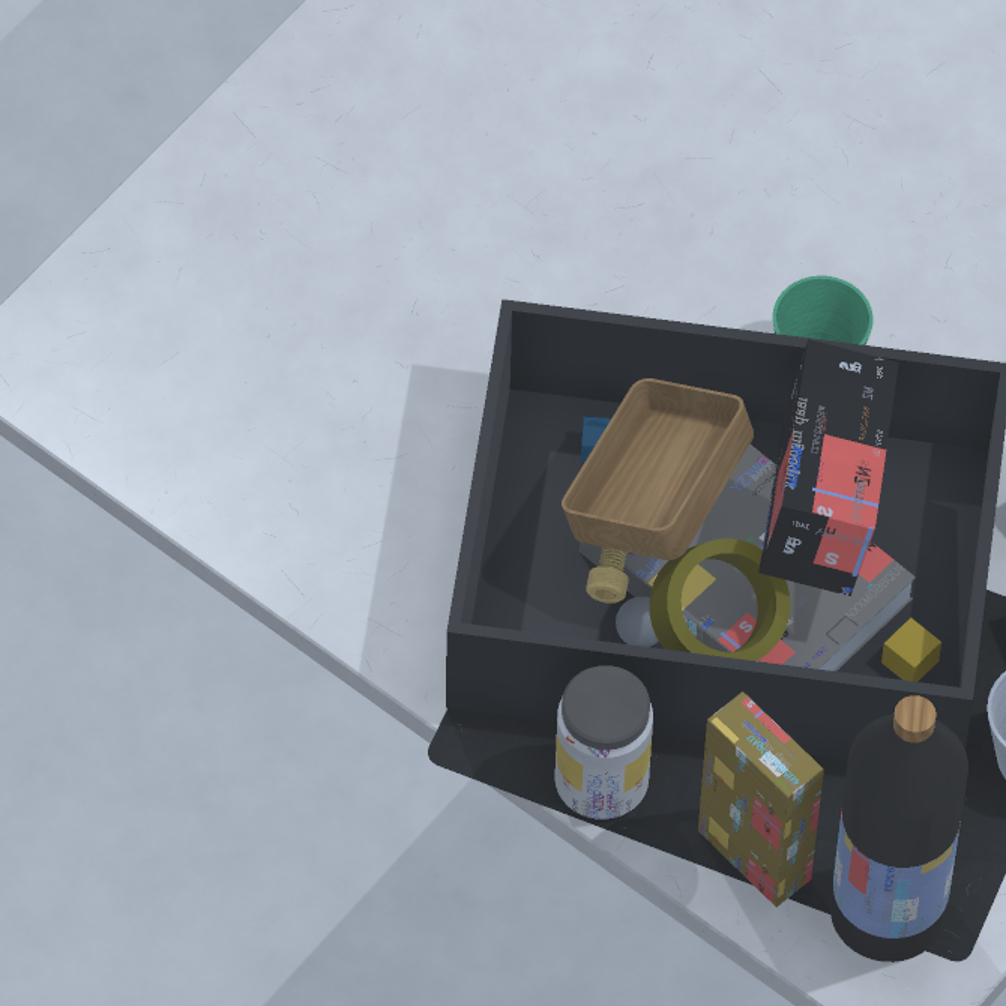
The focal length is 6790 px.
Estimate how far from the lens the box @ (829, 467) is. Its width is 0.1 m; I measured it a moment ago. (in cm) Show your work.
True size = 10.0 cm (as stated)
Edge pixels: (776, 459), (882, 476)
Size in the image = √((882 - 776)² + (476 - 459)²) = 107 px
Distance = focal length · true size / size in the image = 6790 · 10.0 / 107 = 634.6 cm
